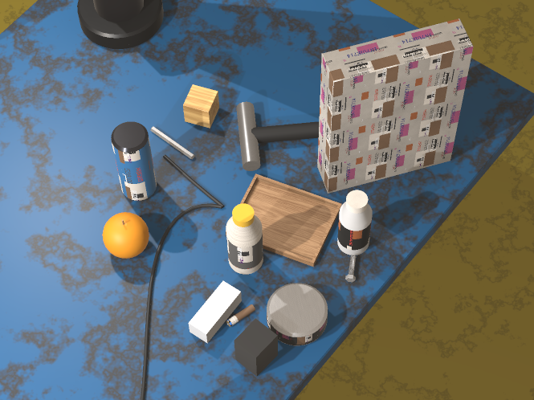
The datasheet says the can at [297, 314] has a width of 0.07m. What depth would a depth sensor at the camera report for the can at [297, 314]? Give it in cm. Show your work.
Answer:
Actual size = 7.0 cm, as given
Edge pixels: (267, 314), (327, 314)
Apparent size = 327 - 267 = 60 px
Focal length ≈ 1250 px
Depth = focal length × actual size / apparent size = 1250 × 7.0 / 60 = 145.8 cm
